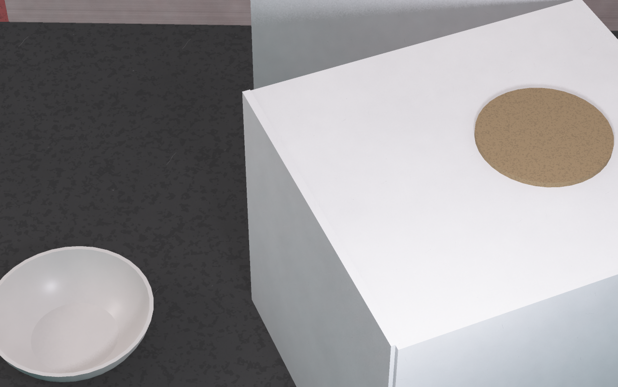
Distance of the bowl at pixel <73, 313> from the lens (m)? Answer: 1.063
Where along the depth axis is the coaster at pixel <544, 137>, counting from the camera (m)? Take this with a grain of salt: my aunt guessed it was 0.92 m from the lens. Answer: 0.887
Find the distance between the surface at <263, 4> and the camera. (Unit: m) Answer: 1.1
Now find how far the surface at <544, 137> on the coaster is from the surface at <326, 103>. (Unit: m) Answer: 0.144
